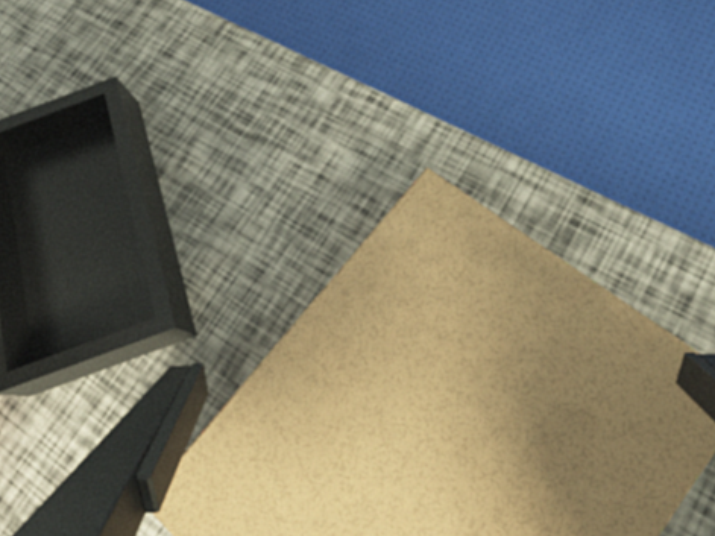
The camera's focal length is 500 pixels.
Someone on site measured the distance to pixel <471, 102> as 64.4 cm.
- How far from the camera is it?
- According to the information above, 64.4 cm.
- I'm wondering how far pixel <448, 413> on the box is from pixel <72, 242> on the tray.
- 9.9 cm
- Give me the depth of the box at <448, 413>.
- The camera is 8.9 cm from the box at <448, 413>.
